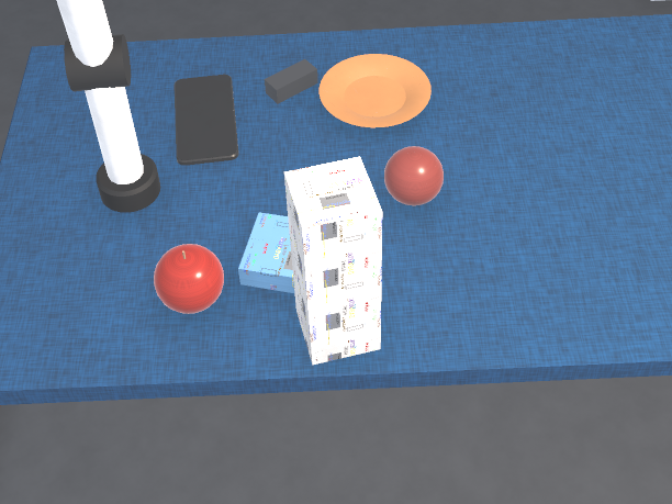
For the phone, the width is 7.2 centimeters.
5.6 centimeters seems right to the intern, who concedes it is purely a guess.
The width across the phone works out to 7.2 centimeters.
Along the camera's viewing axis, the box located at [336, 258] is 87.5 centimeters out.
